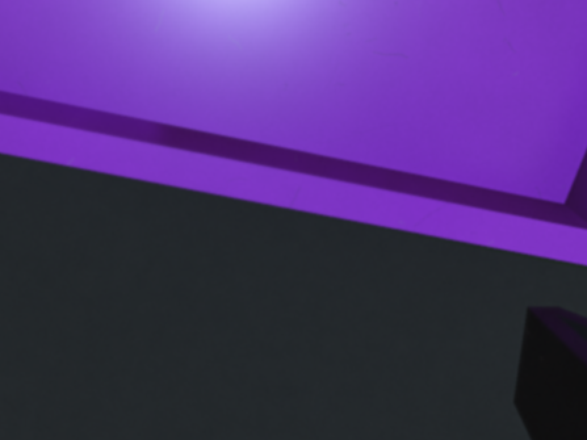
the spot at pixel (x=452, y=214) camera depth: 0.123 m
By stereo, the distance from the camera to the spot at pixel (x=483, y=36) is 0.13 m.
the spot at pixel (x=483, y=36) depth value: 0.13 m
